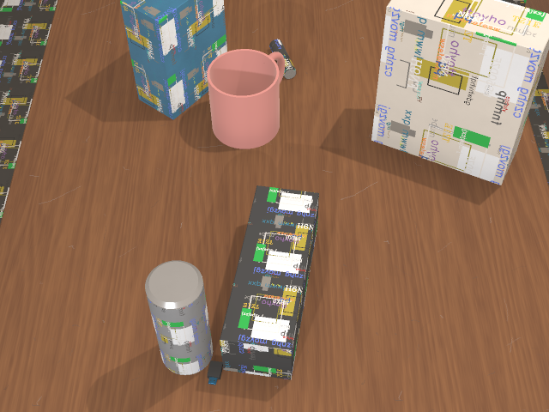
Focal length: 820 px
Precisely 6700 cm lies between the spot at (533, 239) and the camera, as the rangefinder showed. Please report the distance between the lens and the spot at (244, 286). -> The depth is 82.4 cm.
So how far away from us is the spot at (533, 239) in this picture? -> That 6700 cm doesn't fit this picture. I'd estimate 93.4 cm.
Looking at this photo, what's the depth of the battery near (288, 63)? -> It's roughly 110.1 cm from the lens.
